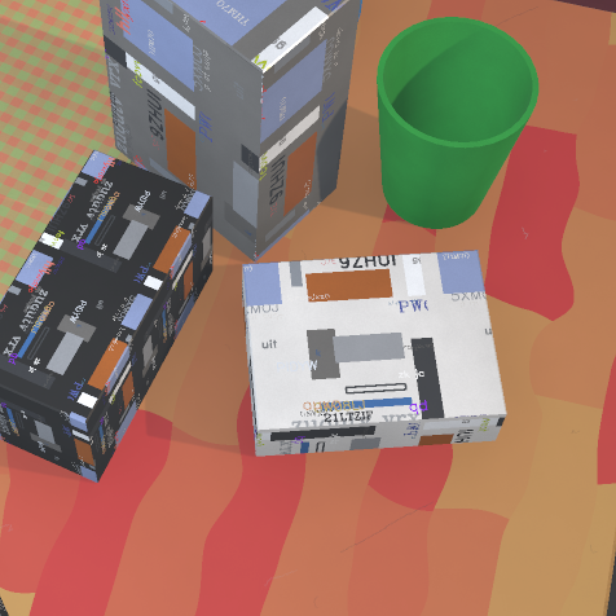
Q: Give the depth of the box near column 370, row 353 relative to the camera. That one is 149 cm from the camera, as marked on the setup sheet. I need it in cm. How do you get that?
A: Distance ≈ 149.0 cm (from the question)
So the depth is 149.0 cm.
